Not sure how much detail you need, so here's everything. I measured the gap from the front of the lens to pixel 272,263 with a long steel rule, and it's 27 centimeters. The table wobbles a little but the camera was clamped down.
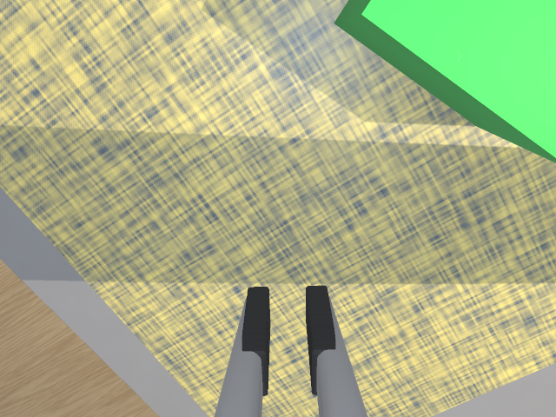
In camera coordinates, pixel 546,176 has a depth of 25 centimeters.
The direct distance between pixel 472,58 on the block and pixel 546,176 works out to 14 centimeters.
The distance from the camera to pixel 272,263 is 27 centimeters.
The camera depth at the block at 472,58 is 14 centimeters.
